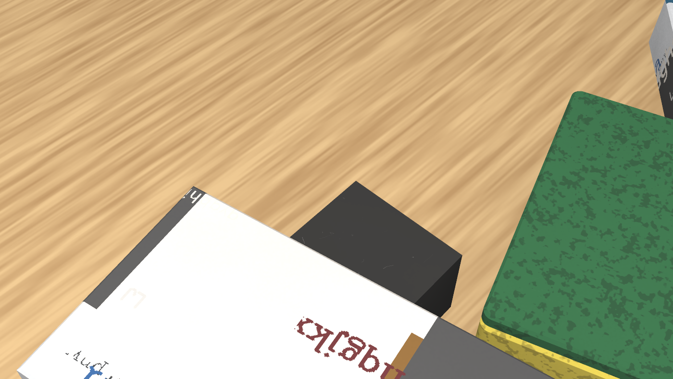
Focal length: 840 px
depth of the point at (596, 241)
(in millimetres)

265 mm.

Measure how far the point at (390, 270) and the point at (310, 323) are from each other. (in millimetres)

65 mm.

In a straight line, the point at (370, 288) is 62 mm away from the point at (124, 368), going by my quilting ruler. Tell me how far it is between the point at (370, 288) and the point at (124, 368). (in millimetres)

62 mm.

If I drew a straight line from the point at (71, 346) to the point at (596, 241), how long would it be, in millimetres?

160 mm.

